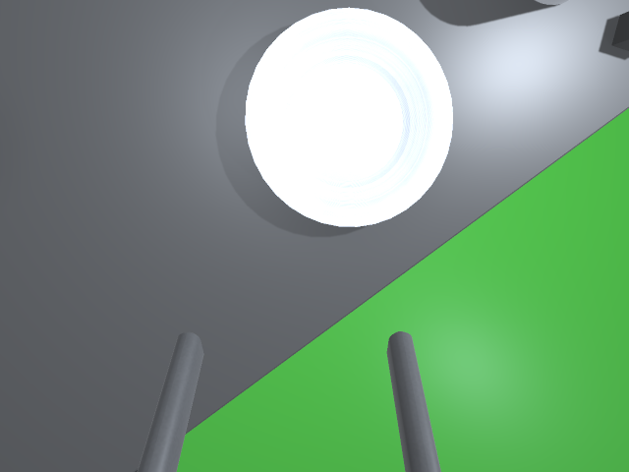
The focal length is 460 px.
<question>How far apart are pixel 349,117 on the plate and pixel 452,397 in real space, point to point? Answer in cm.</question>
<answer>about 103.5 cm</answer>
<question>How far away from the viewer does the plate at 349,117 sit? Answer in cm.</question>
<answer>about 36.2 cm</answer>
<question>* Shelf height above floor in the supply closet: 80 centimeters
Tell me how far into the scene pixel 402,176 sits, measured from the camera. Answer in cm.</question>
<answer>about 36.8 cm</answer>
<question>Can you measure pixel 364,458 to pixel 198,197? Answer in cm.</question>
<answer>about 104 cm</answer>
